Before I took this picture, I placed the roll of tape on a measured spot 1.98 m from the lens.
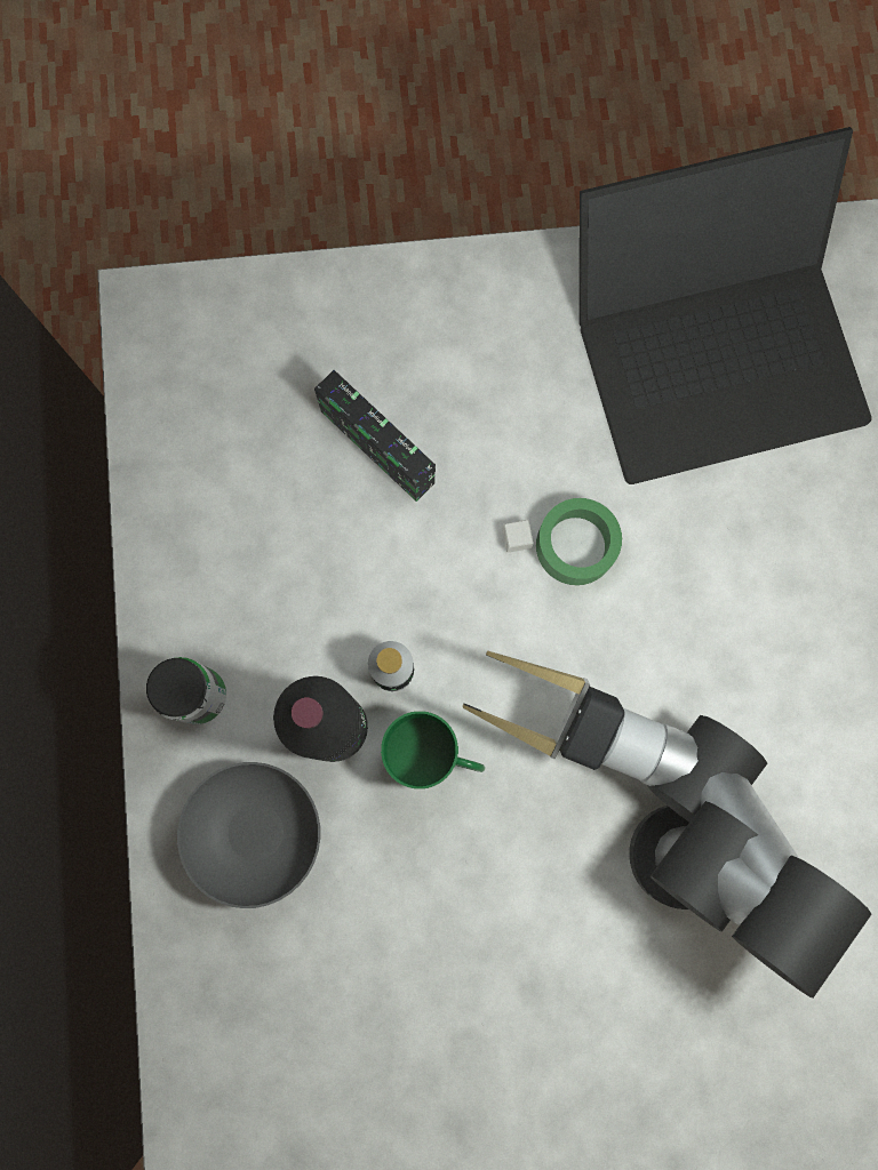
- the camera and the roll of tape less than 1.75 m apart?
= no
